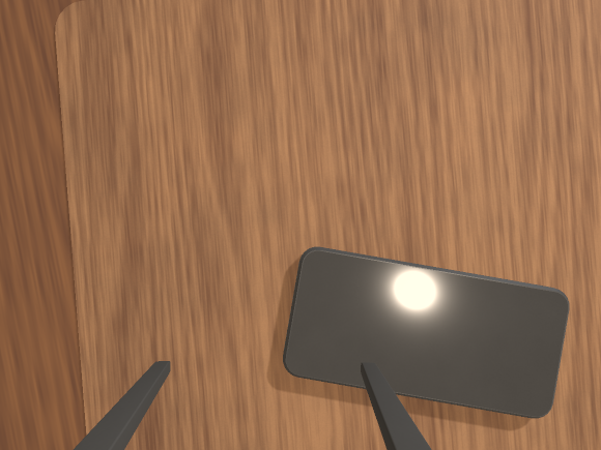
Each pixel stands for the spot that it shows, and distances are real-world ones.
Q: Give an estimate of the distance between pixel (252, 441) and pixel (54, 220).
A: Around 6.5 inches.
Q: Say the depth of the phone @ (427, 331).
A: Around 8 inches.
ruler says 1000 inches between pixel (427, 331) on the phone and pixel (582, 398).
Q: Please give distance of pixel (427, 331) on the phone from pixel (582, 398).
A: I think there's been a mix-up: it looks like 3.8 inches, not 1000 inches.
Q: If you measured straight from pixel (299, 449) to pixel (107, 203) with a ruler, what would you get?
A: Around 6.8 inches.
